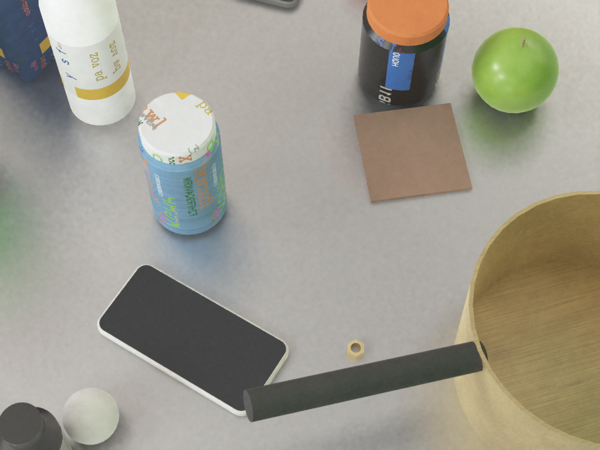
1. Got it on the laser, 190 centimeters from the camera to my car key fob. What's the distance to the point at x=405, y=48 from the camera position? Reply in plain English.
The camera is 93.8 centimeters from the point at x=405, y=48.
